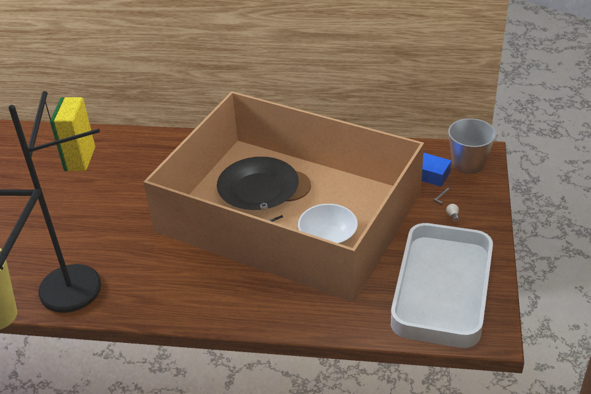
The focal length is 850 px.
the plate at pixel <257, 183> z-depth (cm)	163
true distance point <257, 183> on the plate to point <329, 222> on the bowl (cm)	18
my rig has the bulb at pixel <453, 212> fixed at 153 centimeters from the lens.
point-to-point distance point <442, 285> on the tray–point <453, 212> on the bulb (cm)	17
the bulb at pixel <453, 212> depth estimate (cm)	153
